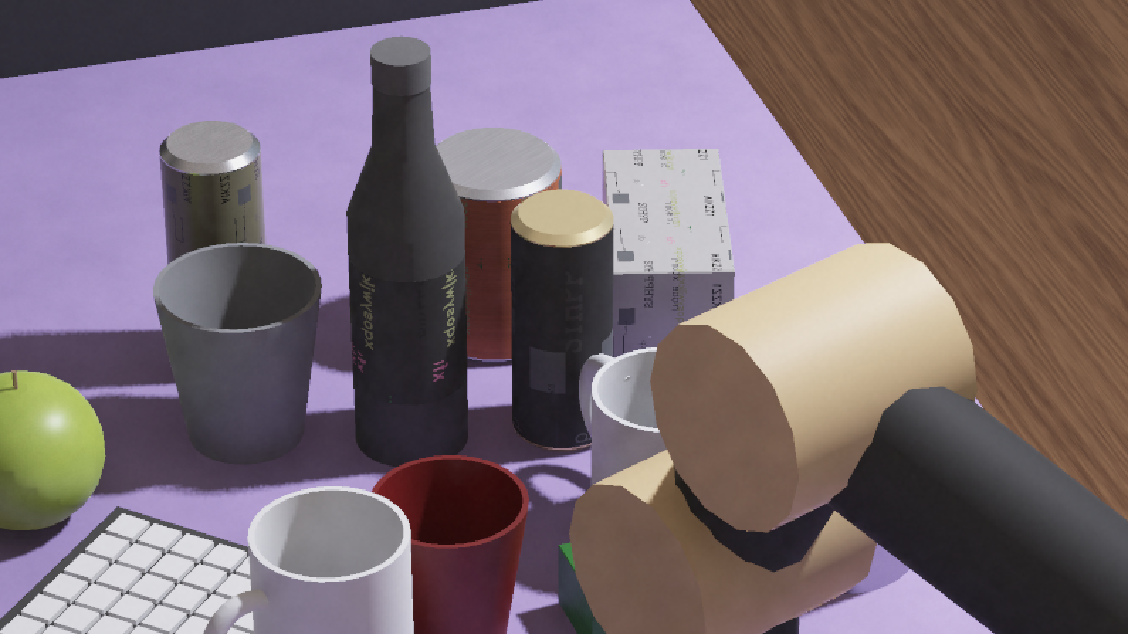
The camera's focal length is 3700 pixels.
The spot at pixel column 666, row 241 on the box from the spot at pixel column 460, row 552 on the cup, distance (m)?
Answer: 0.3
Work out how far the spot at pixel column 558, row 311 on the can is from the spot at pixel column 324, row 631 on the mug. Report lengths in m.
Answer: 0.28
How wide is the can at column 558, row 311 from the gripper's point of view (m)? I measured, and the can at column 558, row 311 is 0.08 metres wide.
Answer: 0.08
